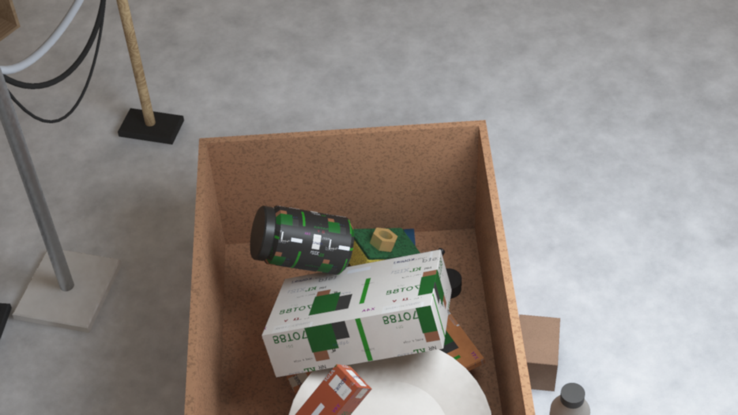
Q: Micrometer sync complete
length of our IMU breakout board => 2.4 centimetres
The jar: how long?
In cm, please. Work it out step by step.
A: Distance from the camera ≈ 163.0 cm
Opposite edges: (251, 231), (353, 247)
Span in pixels = √((353 − 251)² + (247 − 231)²) = 103 px
Focal length ≈ 1240 px
True span = distance from the camera × span in pixels / focal length = 163.0 × 103 / 1240 = 13.5 cm
